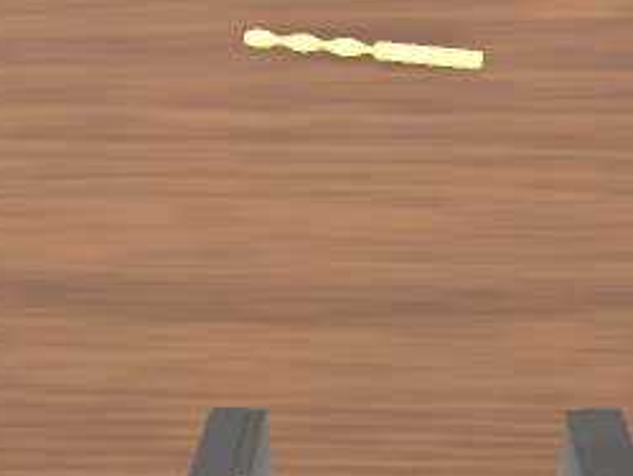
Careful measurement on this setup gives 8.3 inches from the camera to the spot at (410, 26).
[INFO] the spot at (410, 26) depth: 8.3 inches
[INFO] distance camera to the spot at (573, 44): 8.1 inches
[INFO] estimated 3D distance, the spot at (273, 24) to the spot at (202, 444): 5.3 inches
